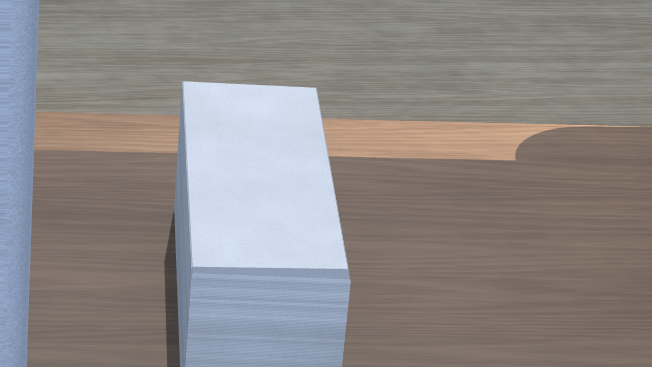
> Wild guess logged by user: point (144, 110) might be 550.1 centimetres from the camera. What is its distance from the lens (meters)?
About 3.801 meters
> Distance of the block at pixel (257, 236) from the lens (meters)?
About 0.683 meters
